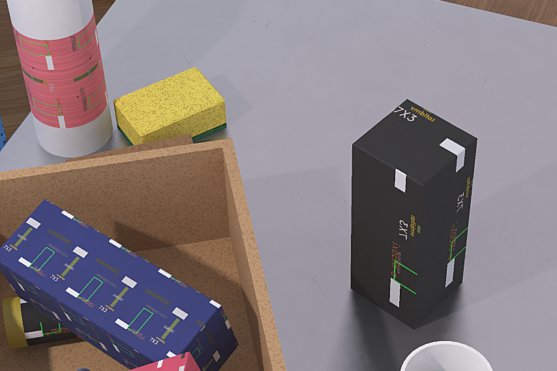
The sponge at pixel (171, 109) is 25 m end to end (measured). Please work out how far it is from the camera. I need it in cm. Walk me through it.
25 m can't be right, so I'll go by the picture.
Physical size ≈ 10.5 cm
Edges: (122, 133), (219, 94)
Size in pixels = √((219 − 122)² + (133 − 94)²) = 105 px
Focal length ≈ 1380 px
Distance from the camera = focal length × physical size ÷ size in pixels = 1380 × 10.5 ÷ 105 = 138.0 cm
